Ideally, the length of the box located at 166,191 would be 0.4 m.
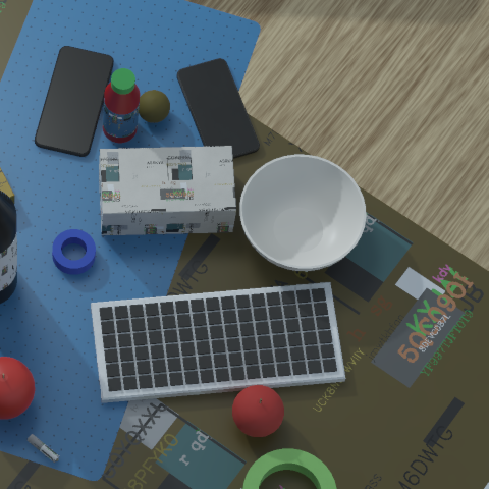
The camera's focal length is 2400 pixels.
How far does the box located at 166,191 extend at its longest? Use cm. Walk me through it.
Depth ≈ 299.6 cm
Opposite edges: (100, 192), (234, 189)
Apparent size = √((234 - 100)² + (192 - 189)²) = 134 px
True size = depth · apparent size / focal length = 299.6 · 134 / 2400 = 16.7 cm
